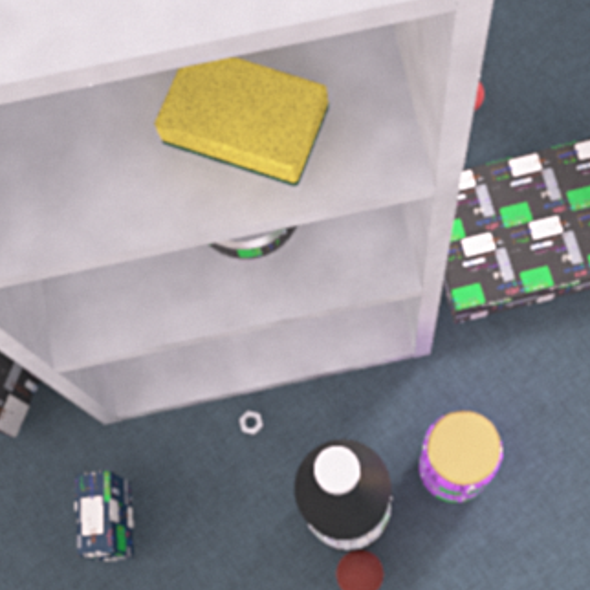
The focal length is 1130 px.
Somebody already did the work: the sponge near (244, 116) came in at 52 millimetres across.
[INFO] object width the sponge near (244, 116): 52 millimetres
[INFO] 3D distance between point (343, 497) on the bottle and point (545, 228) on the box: 336 millimetres
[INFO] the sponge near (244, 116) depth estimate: 552 millimetres
